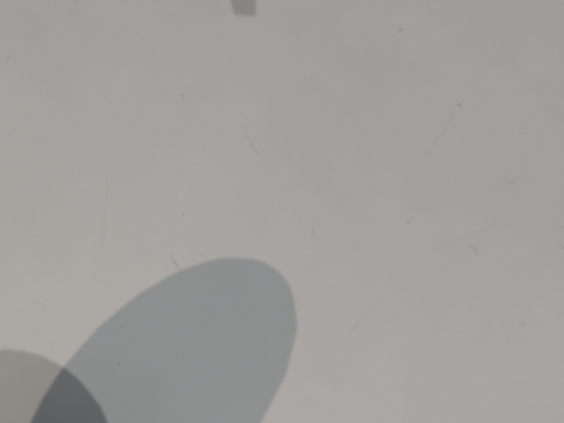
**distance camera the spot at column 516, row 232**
About 28.8cm from the camera.

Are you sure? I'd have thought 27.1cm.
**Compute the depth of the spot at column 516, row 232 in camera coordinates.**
The depth is 28.8cm.

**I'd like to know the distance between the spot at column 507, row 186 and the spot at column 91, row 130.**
roughly 13.1cm

